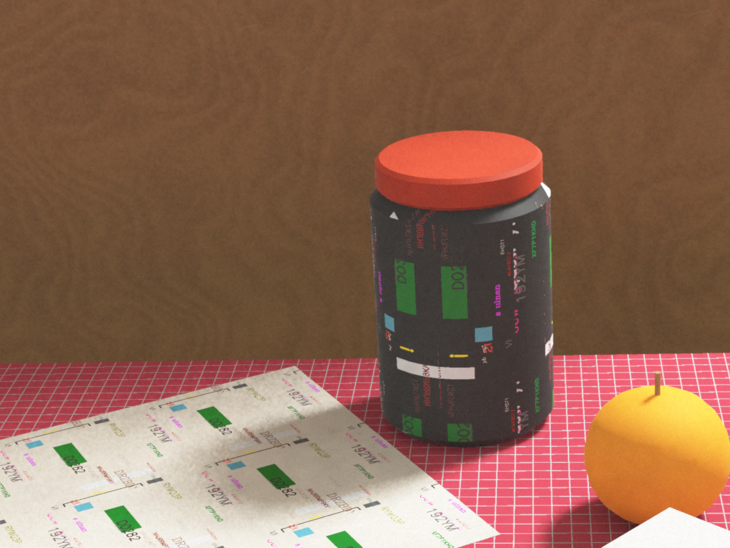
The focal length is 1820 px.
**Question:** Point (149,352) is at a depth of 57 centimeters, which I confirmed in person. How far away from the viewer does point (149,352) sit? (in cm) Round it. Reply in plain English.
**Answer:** Relative to the camera, point (149,352) sits at a depth of 57 centimeters.

